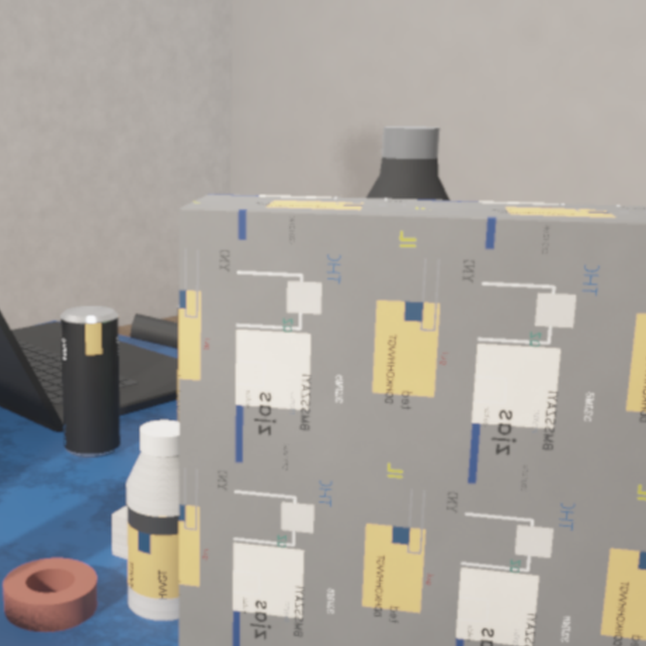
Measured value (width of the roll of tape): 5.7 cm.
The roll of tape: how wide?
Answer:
5.7 cm
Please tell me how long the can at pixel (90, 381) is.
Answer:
13.7 cm
